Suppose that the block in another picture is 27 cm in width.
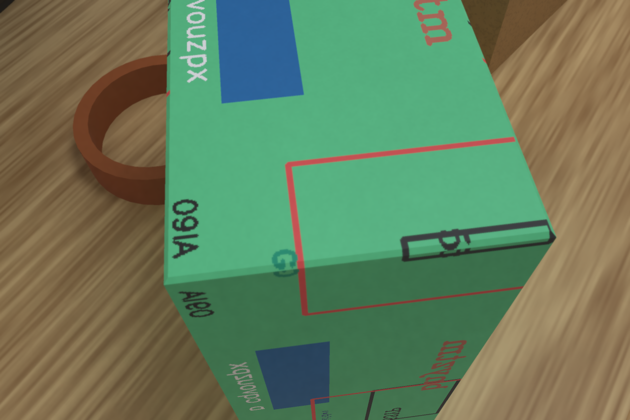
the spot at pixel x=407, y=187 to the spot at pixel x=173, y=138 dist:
4 cm
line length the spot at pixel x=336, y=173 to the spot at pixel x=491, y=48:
28 cm
